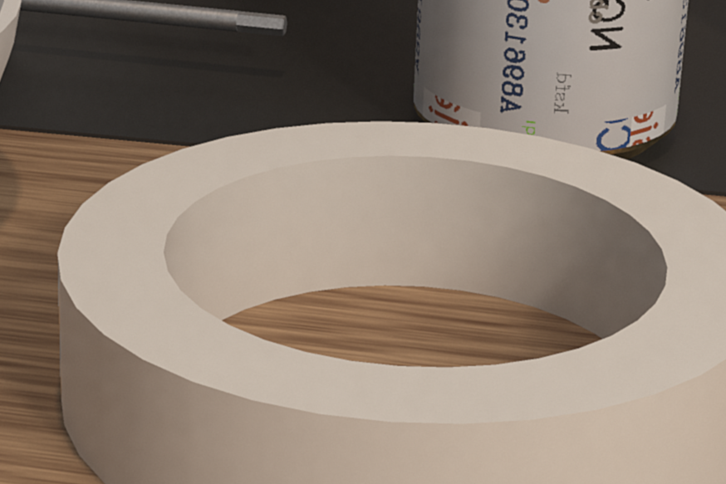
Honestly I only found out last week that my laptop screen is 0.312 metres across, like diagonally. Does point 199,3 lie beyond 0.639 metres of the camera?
No.
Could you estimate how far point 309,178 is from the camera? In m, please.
0.367 metres.
